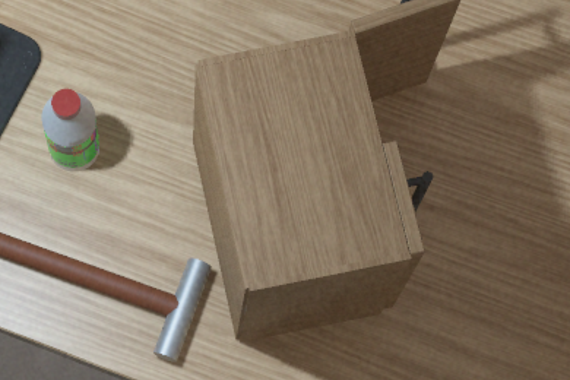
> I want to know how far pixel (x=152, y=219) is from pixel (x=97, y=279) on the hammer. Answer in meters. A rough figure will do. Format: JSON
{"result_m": 0.1}
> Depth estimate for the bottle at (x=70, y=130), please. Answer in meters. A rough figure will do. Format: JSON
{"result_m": 1.8}
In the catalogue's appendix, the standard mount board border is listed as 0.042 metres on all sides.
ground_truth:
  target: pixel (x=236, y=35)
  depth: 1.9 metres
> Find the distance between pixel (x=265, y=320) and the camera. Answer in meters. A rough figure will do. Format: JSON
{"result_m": 1.7}
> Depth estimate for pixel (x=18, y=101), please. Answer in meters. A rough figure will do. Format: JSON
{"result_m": 1.9}
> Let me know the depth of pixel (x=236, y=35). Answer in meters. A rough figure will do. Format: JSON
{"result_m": 1.9}
